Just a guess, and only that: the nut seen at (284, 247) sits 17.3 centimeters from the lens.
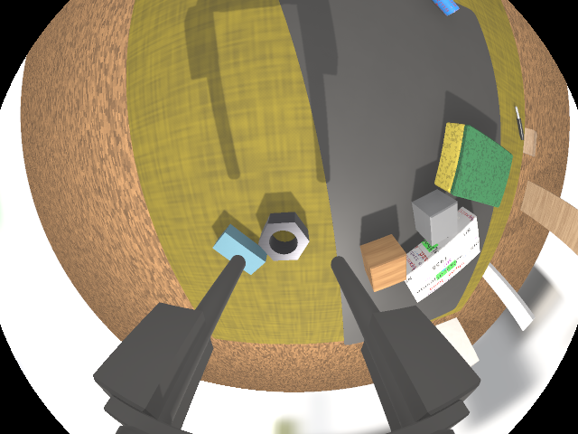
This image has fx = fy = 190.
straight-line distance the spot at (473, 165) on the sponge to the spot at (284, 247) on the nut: 19.7 centimeters
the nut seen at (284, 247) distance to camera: 17.8 centimeters
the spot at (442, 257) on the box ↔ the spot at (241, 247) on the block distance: 21.4 centimeters
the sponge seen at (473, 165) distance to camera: 11 centimeters
